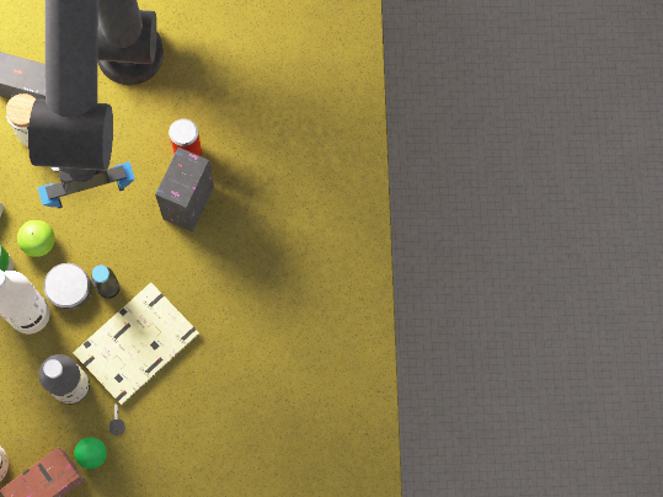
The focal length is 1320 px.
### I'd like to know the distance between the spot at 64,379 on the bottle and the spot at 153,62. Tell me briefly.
Close to 0.65 m.

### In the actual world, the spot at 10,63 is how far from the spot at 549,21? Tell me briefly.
approx 1.64 m

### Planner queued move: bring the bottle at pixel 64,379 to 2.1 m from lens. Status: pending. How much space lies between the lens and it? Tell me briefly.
2.26 m from the camera.

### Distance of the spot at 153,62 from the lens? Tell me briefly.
The camera is 2.52 m from the spot at 153,62.

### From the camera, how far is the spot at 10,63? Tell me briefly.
2.49 m, roughly.

